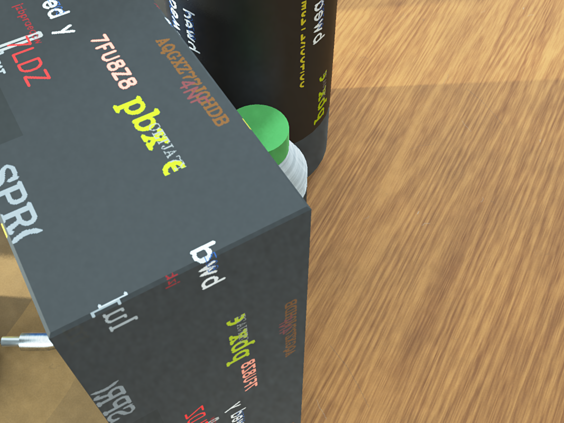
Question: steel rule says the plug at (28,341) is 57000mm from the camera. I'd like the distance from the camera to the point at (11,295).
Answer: 367mm.

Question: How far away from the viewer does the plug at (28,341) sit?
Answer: That 57000mm doesn't fit this picture. I'd estimate 341mm.

